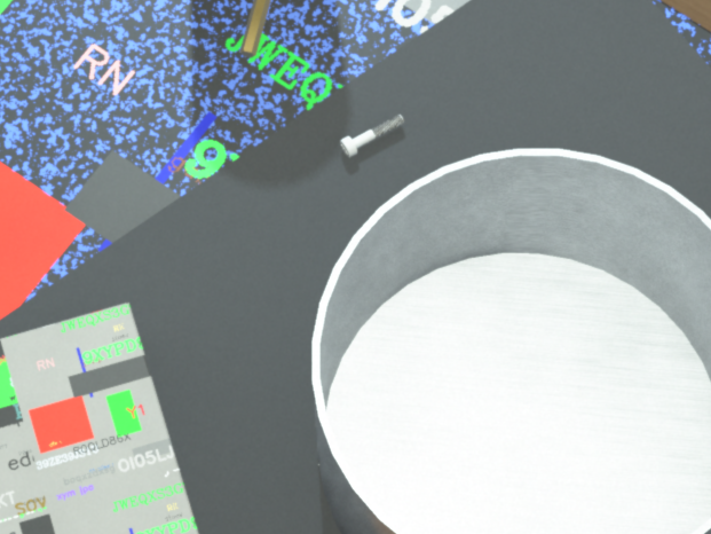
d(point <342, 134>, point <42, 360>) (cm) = 20
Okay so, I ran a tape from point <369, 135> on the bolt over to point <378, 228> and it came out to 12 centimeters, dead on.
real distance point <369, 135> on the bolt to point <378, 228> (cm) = 12
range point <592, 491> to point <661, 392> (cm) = 5
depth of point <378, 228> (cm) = 105
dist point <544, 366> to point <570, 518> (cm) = 7
